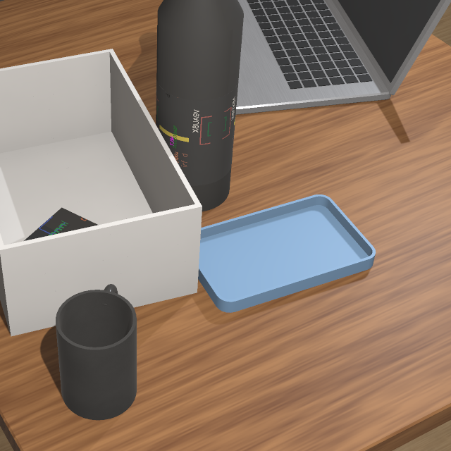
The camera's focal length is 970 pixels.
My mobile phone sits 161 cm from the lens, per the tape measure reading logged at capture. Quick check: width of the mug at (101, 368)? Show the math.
Depth ≈ 86.7 cm
Edge pixels: (58, 351), (136, 351)
Span in pixels = 136 − 58 = 78 px
Physical span = depth × span in pixels ÷ focal length = 86.7 × 78 ÷ 970 = 7.0 cm
